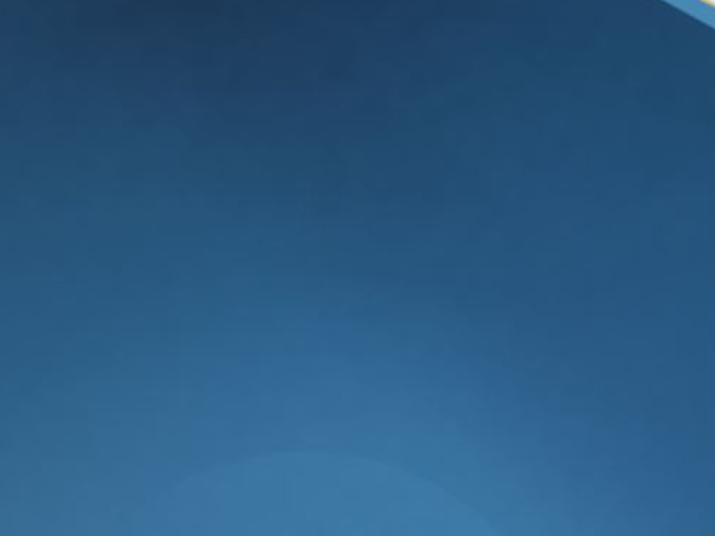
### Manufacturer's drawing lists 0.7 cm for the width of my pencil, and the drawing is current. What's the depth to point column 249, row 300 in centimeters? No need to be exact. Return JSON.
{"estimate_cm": 28}

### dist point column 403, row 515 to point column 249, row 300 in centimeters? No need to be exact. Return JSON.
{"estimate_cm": 4}

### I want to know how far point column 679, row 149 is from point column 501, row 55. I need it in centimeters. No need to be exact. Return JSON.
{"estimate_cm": 3}

